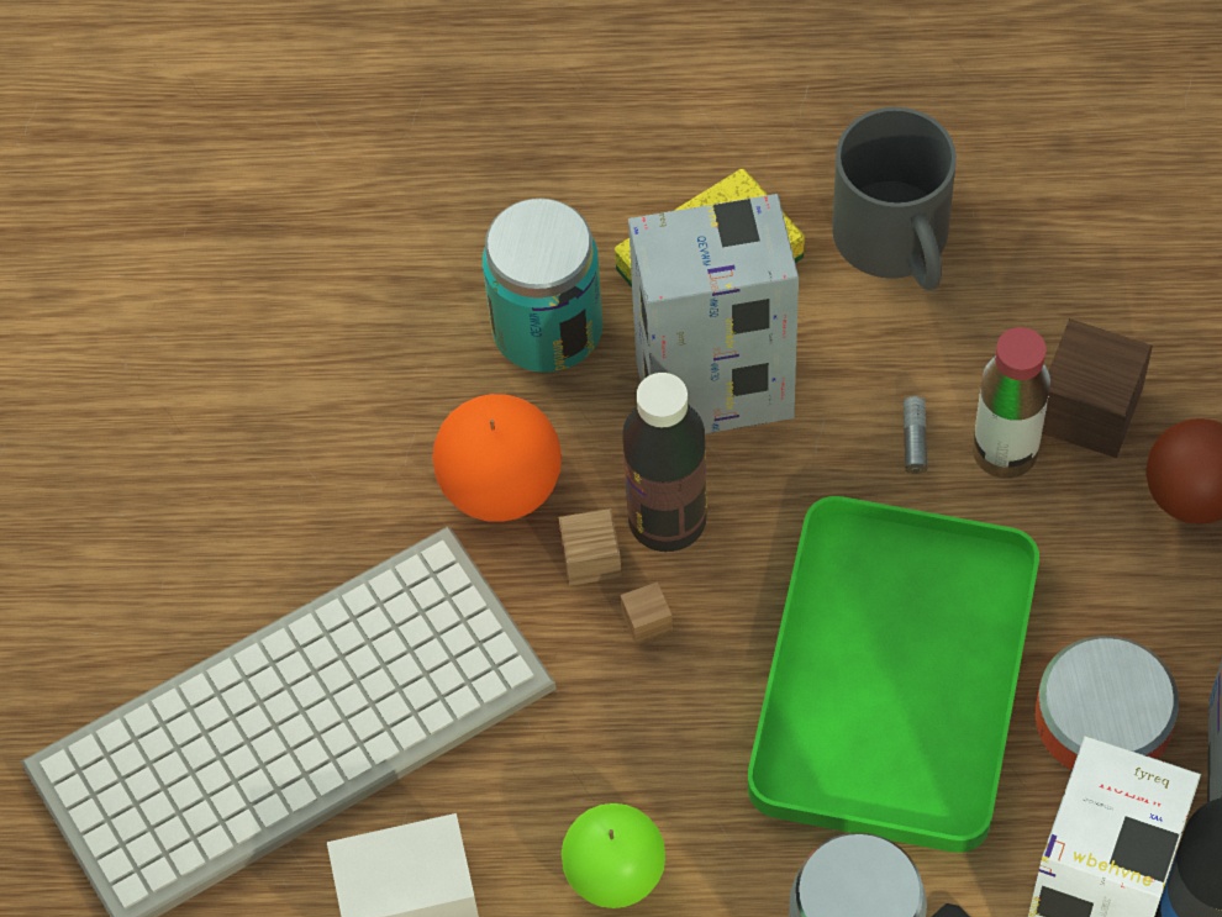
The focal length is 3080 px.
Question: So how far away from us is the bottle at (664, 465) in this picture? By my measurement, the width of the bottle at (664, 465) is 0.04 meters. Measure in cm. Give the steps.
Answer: Actual span ≈ 4.0 cm (your figure)
Opposite edges: (625, 464), (705, 459)
Apparent span = √((705 − 625)² + (464 − 459)²) = 80 px
Depth = focal length × actual span / apparent span = 3080 × 4.0 / 80 = 154.0 cm
